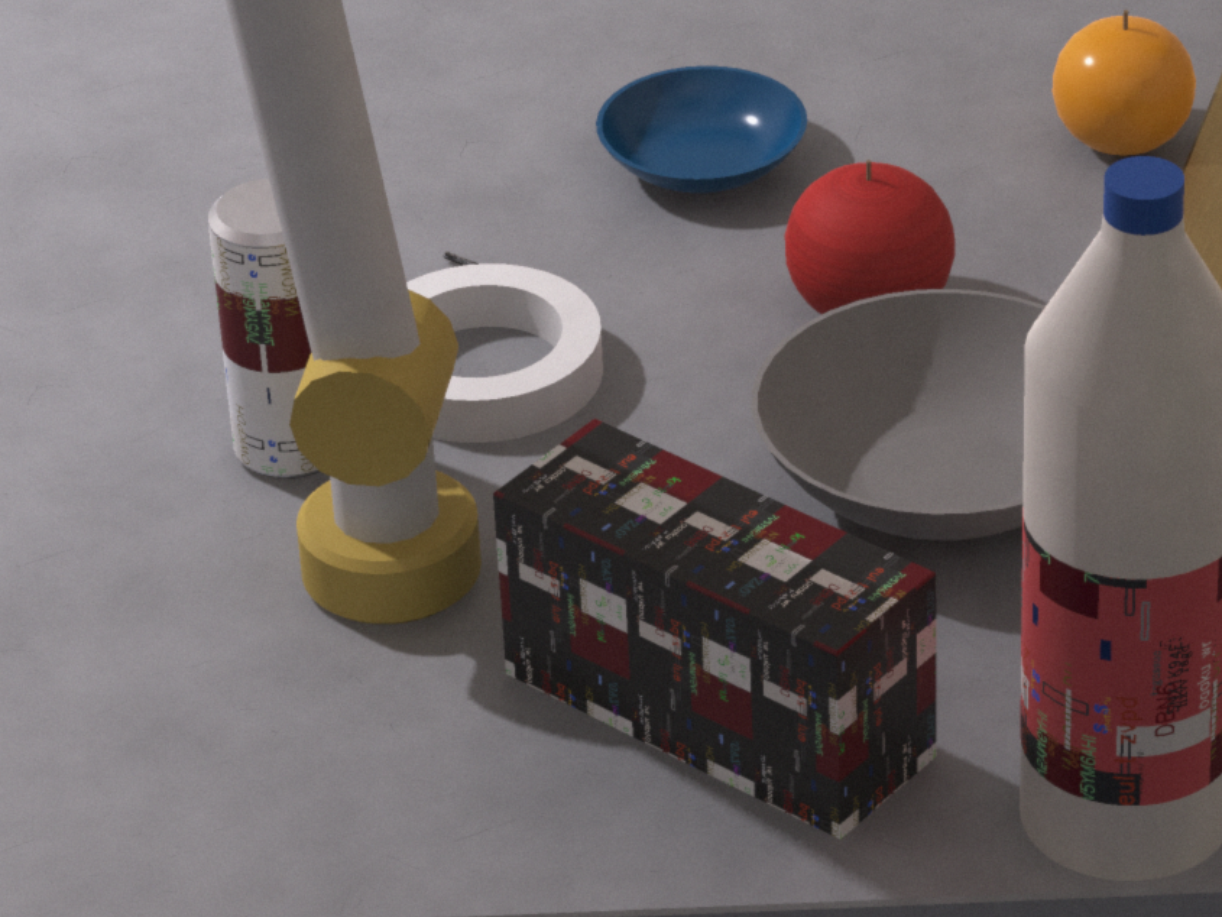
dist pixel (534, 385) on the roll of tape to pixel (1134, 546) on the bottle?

0.43 m or so.

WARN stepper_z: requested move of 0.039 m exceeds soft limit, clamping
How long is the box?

close to 0.21 m

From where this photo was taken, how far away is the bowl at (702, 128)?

Maybe 2.36 m.

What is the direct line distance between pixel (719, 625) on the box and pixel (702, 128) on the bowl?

They're about 0.51 m apart.

